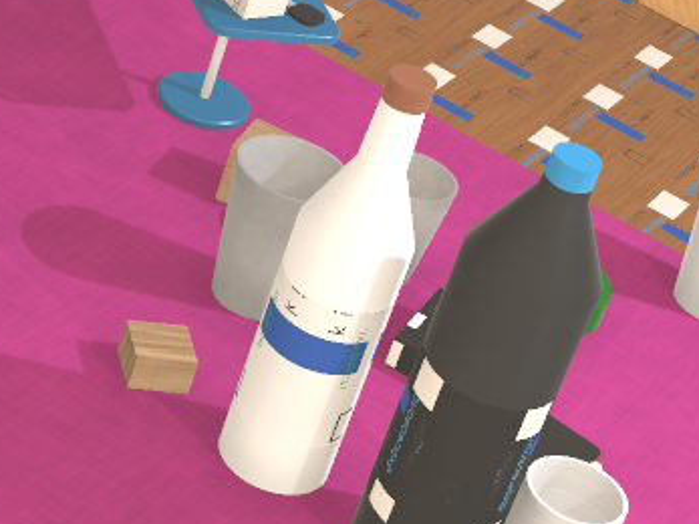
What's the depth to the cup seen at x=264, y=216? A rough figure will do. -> 1.8 m
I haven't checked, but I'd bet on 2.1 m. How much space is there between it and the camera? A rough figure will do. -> 1.8 m
